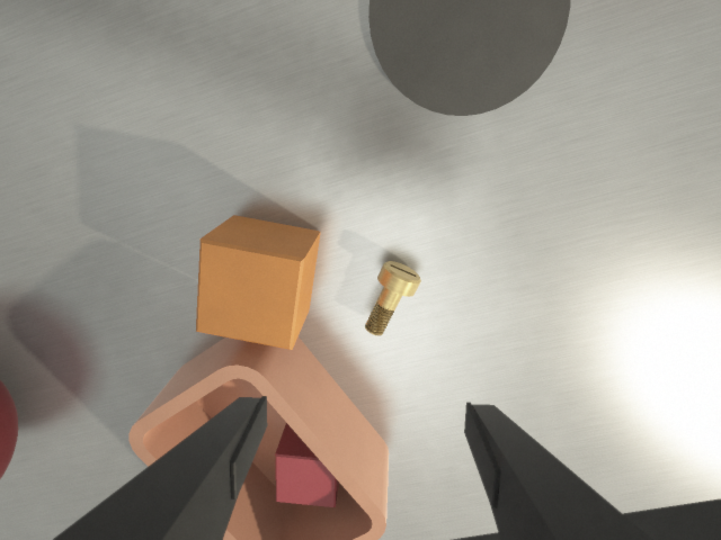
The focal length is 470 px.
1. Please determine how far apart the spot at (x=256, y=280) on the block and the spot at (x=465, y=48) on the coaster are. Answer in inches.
5.9
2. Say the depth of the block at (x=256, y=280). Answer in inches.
8.8
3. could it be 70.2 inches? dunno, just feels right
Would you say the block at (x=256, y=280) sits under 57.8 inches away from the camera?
yes
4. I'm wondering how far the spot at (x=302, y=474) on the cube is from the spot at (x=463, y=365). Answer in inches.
4.6
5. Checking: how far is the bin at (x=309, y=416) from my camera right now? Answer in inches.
9.9
